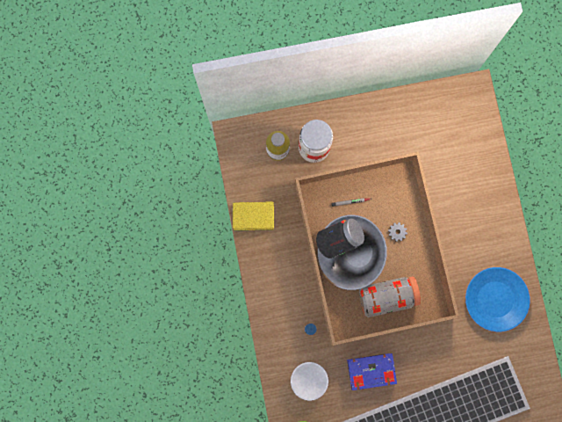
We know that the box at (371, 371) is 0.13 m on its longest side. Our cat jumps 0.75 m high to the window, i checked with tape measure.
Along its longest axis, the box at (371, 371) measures 0.13 m.
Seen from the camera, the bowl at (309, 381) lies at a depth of 2.65 m.
